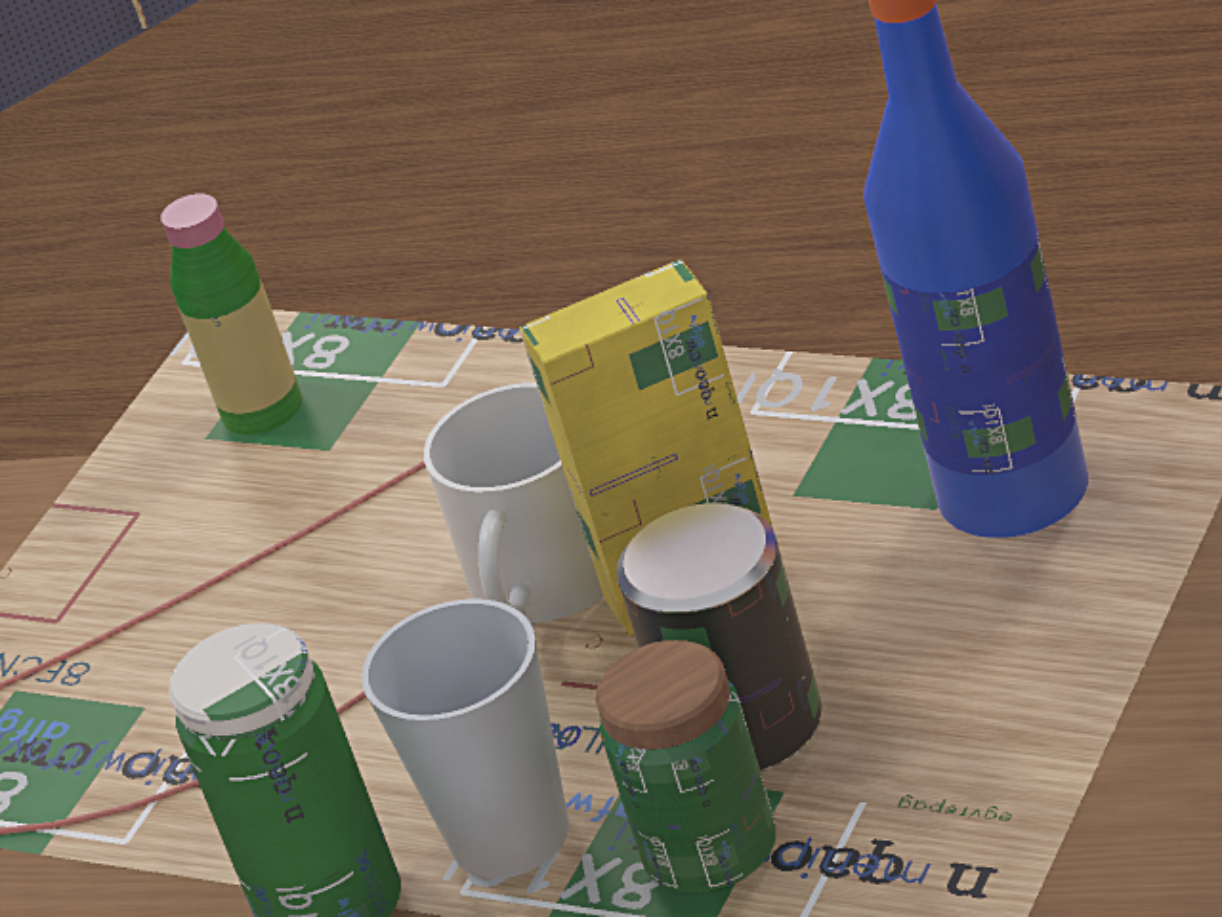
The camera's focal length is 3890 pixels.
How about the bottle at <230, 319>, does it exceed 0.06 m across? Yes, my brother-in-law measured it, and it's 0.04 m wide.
No.
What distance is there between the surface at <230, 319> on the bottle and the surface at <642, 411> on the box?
~0.29 m.
